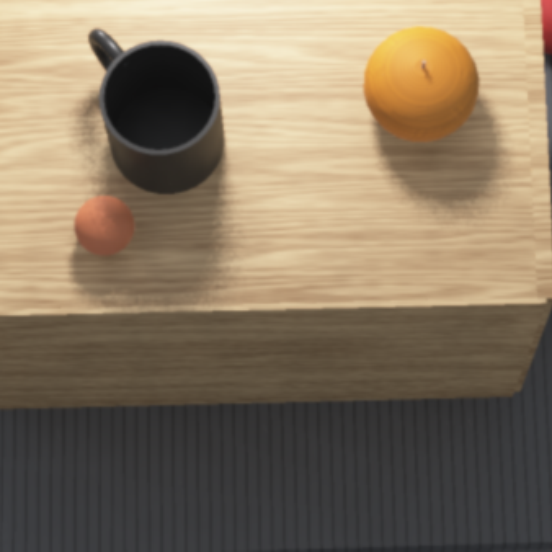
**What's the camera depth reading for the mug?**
about 1.72m

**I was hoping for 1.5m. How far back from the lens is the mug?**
about 1.72m

